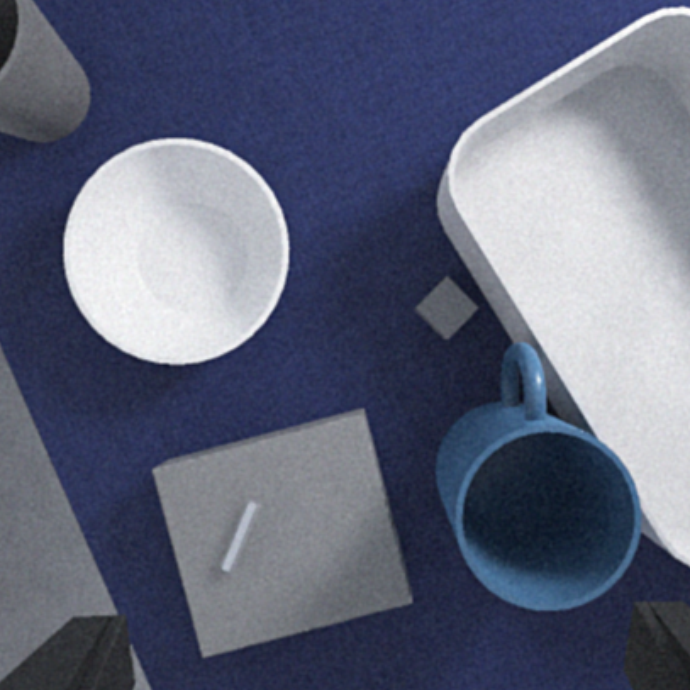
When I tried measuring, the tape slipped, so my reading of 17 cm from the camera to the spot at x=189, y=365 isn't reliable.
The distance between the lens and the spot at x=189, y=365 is 43.5 cm.
